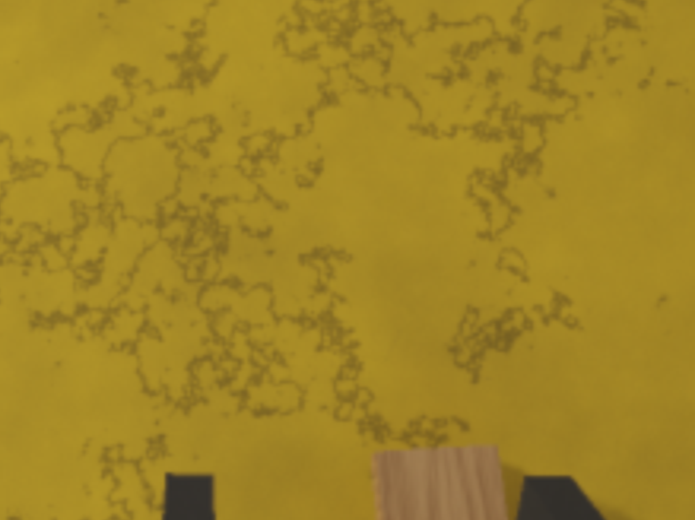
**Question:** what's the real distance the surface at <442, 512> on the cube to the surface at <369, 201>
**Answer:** approx. 119 millimeters

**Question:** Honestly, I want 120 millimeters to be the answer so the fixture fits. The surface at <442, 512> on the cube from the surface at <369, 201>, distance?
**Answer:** approx. 119 millimeters

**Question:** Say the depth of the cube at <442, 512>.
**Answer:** approx. 240 millimeters

